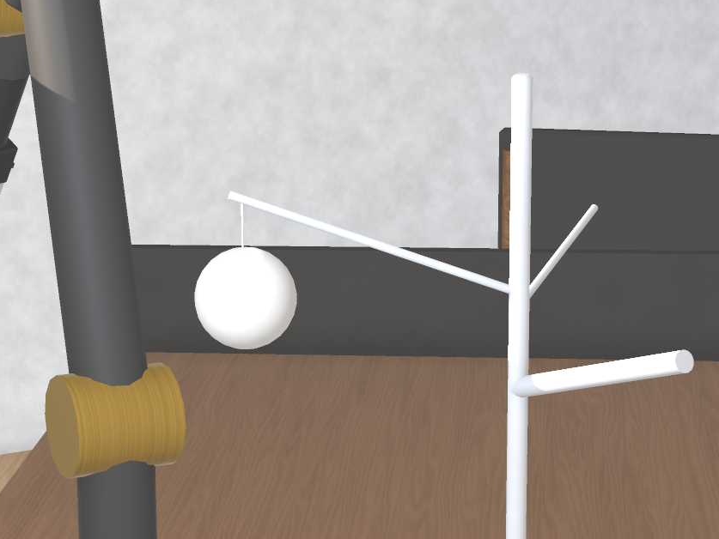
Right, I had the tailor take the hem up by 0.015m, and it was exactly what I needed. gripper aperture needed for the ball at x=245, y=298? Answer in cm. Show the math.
Depth ~ 142.5 cm
Endpoints: (195, 298), (295, 298)
Size in the image = 295 - 195 = 100 px
Focal length ~ 2270 px
Actual size = depth * size in the image / focal length = 142.5 * 100 / 2270 = 6.3 cm
